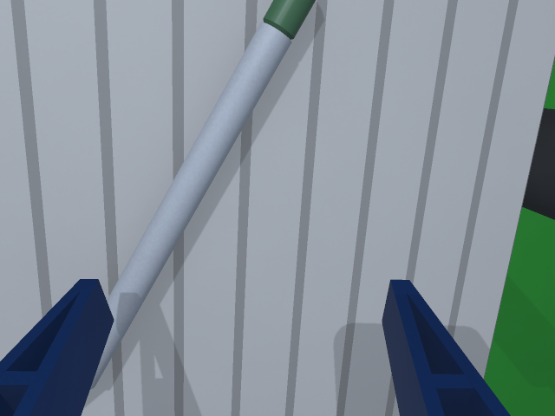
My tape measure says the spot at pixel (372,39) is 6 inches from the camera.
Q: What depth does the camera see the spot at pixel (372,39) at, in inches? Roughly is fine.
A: 6 inches
